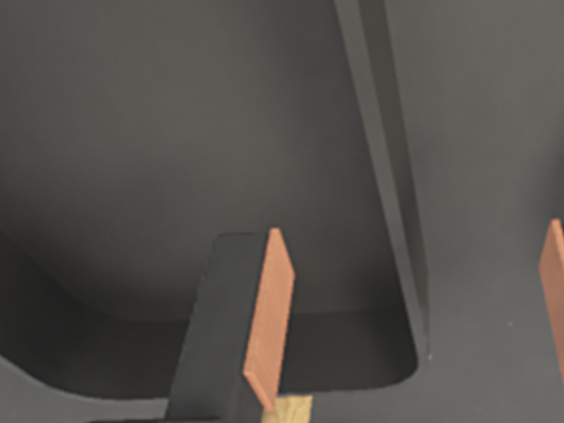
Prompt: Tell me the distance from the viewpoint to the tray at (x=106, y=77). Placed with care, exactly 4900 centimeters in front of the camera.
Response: That 4900 centimeters doesn't fit this picture. I'd estimate 18.1 centimeters.

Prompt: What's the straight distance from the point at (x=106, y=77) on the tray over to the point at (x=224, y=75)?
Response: 3.5 centimeters.

